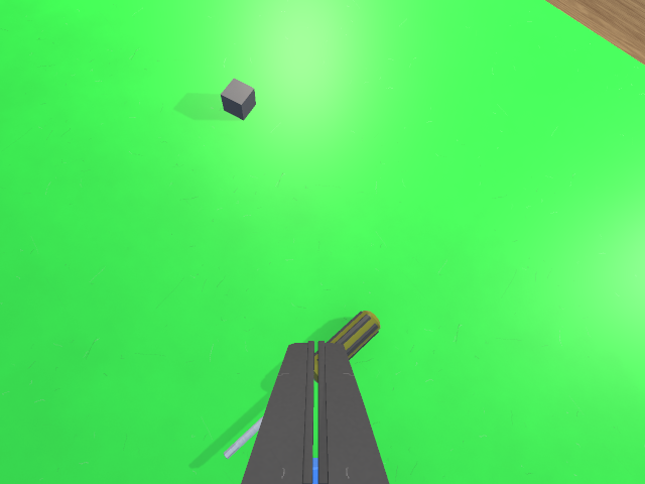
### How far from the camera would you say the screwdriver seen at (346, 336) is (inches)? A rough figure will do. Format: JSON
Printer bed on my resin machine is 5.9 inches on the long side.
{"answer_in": 12}

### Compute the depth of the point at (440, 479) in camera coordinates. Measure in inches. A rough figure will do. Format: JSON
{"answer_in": 12}

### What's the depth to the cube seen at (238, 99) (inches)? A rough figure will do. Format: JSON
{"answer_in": 15}

